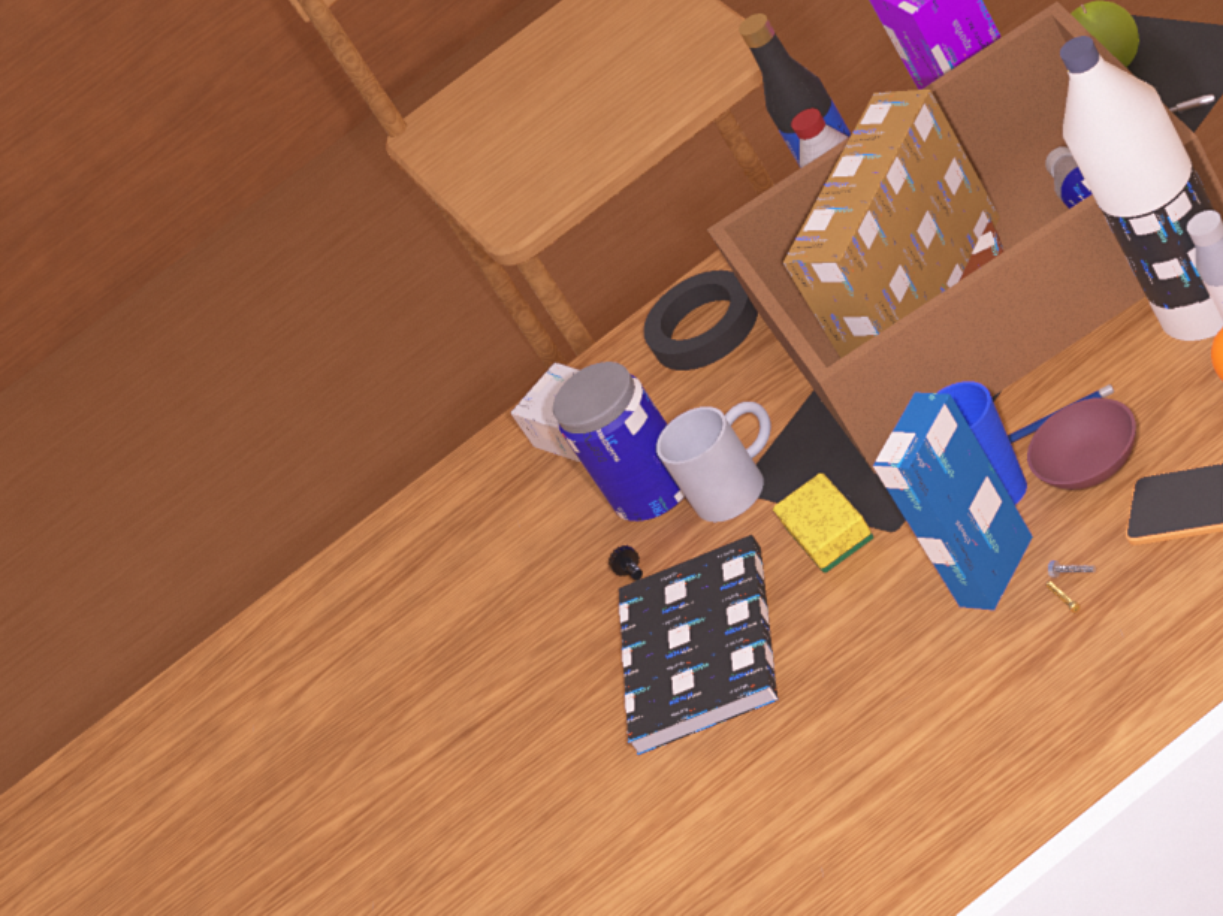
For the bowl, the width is 0.3 ft.
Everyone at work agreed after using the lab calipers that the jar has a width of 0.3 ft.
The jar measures 0.3 ft across.
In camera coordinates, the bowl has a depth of 10.8 ft.
